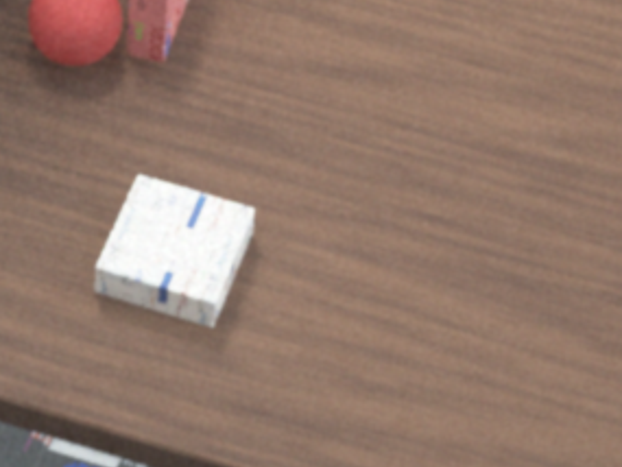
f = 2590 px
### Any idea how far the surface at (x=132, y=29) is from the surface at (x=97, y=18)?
0.04 m or so.

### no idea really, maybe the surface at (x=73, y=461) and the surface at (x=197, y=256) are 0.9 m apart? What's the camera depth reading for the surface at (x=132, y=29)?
1.72 m, roughly.

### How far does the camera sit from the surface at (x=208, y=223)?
About 1.62 m.

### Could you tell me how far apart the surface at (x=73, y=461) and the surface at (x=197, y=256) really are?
About 0.93 m.

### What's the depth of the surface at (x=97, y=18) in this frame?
It's about 1.69 m away.

